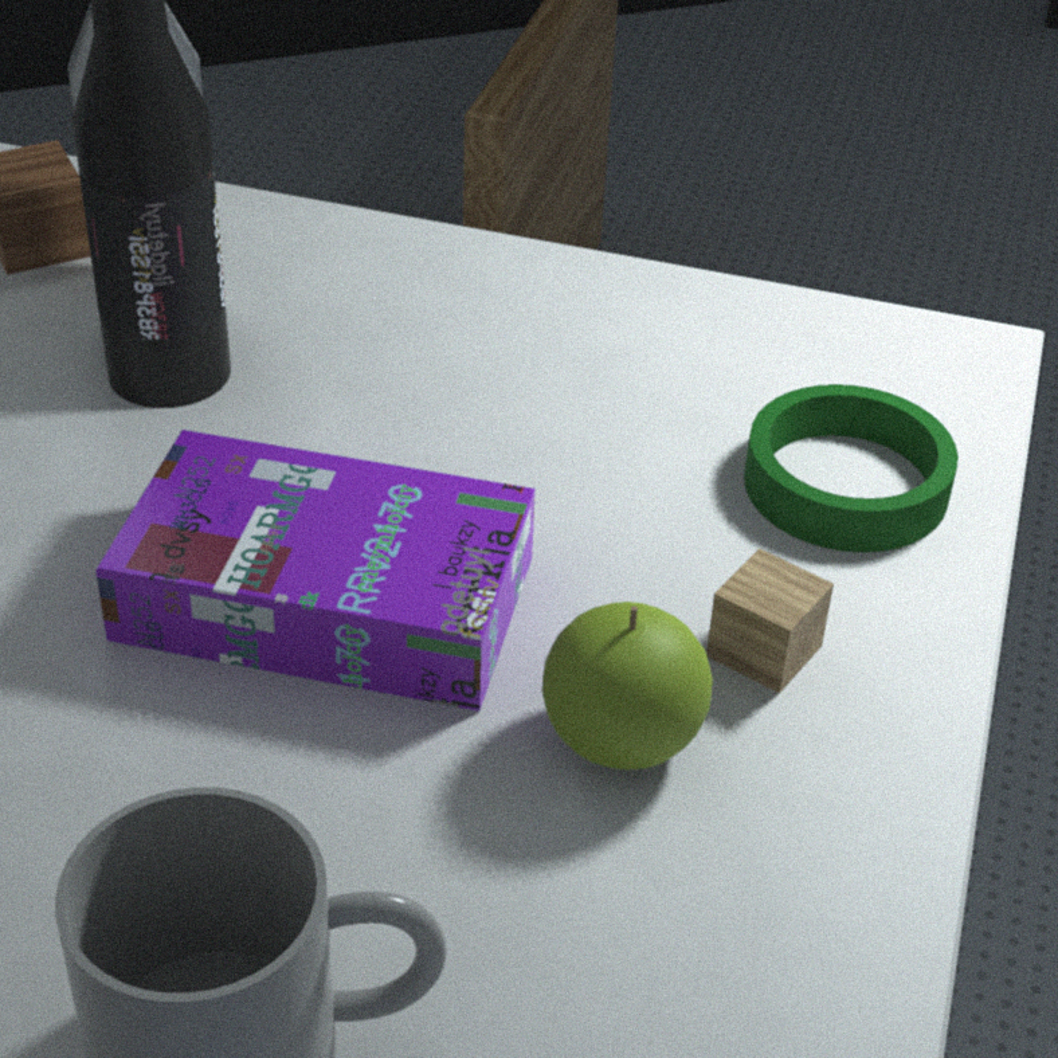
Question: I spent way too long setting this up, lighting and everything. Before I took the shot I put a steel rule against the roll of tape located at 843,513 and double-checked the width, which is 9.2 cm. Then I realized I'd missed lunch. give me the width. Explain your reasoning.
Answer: True size = 9.2 cm, as given
So the width is 9.2 cm.
